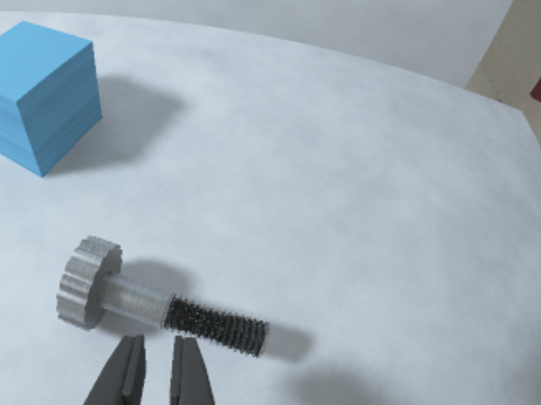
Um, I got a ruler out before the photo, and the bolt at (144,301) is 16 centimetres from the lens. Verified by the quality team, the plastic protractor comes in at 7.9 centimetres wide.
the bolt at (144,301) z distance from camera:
16 centimetres
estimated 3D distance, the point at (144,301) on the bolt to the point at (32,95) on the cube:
12.4 centimetres
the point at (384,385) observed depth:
19.4 centimetres
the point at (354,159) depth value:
28.6 centimetres
